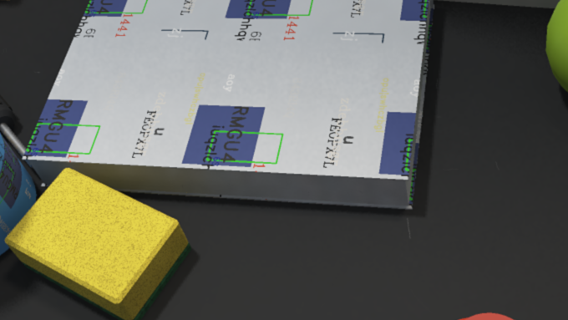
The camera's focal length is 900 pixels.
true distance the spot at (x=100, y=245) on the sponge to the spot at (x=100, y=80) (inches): 4.8
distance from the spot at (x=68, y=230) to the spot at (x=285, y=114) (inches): 5.5
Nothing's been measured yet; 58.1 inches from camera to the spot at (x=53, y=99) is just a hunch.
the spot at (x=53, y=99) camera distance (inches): 22.6
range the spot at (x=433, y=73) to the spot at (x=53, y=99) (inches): 9.5
